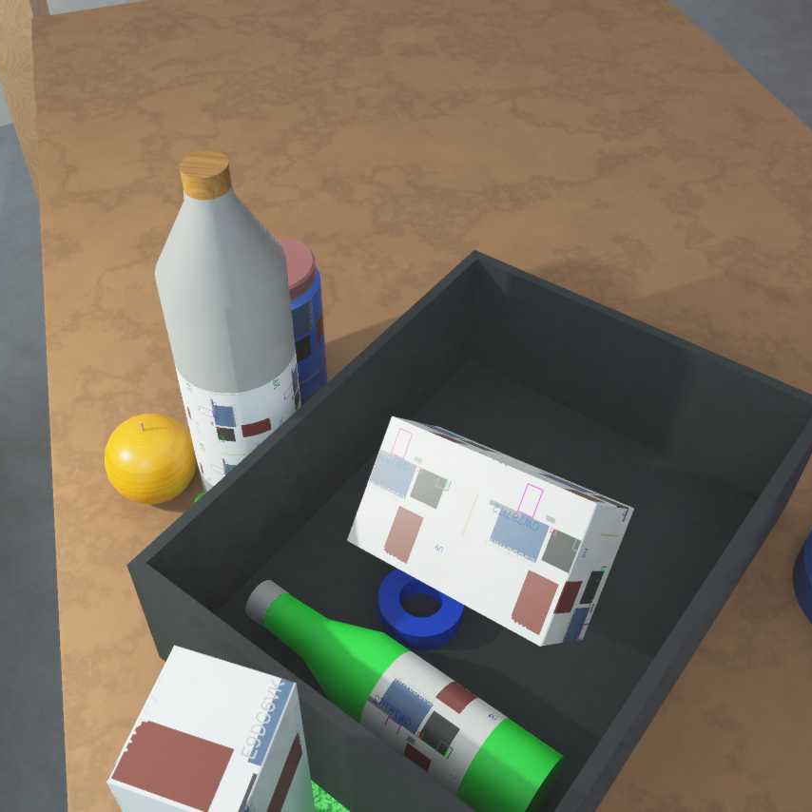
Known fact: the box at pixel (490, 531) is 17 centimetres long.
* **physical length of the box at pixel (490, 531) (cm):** 17
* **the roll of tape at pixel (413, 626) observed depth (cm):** 68
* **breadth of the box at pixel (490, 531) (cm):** 10
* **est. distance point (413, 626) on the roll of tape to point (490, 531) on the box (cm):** 10
